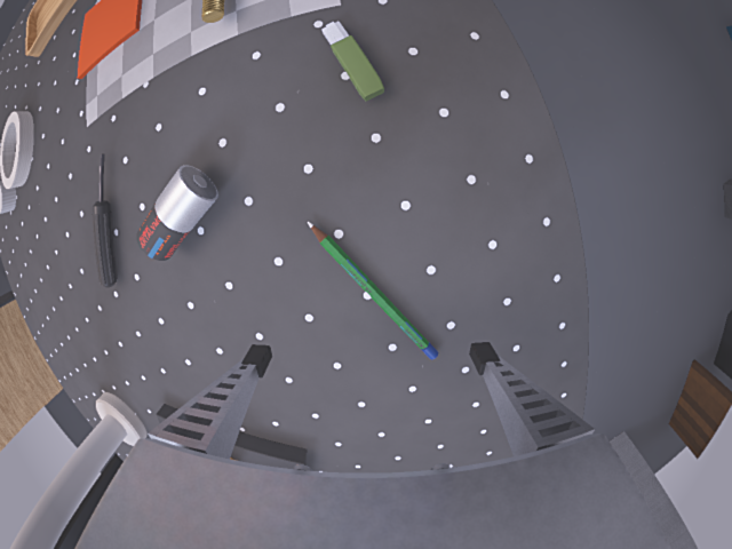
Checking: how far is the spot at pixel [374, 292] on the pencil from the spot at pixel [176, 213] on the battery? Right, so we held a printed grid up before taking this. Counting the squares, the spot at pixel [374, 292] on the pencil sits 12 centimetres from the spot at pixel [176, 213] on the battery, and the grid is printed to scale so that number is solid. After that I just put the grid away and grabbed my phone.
12 centimetres
